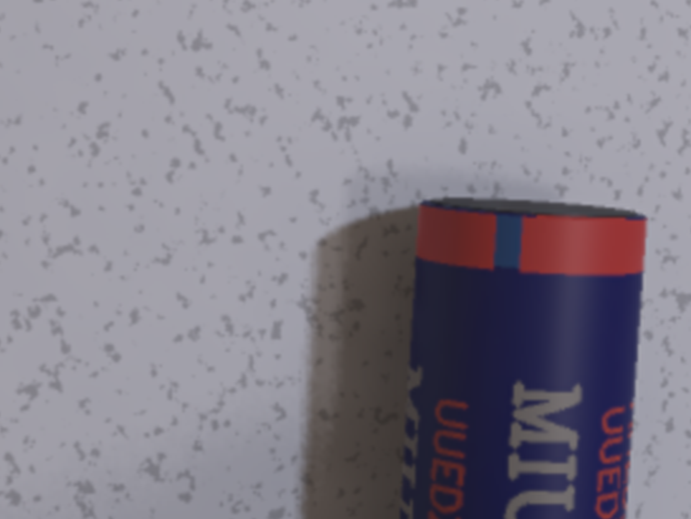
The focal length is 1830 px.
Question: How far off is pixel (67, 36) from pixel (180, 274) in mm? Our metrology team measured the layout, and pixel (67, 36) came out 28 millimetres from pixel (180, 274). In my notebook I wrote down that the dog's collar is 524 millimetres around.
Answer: 28 millimetres.

